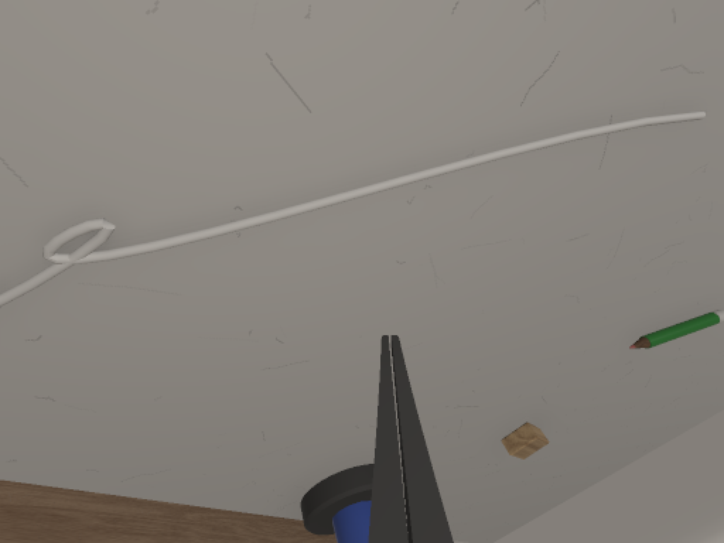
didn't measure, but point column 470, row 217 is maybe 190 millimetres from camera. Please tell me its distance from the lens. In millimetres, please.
201 millimetres
